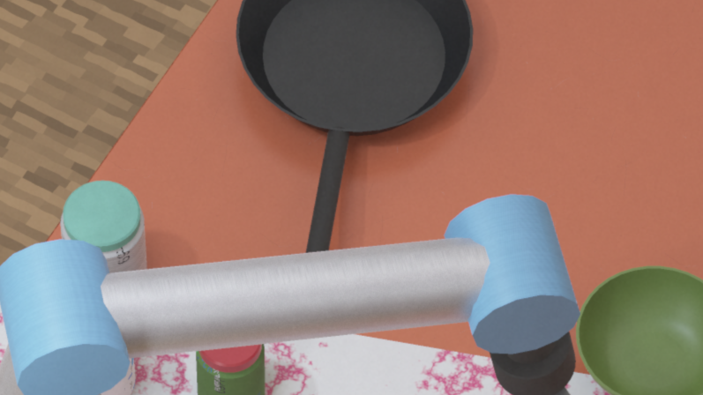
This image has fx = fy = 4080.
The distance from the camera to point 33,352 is 3.41 m.
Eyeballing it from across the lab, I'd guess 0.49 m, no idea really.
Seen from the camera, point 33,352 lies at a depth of 3.41 m.
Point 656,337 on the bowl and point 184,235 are 0.48 m apart.
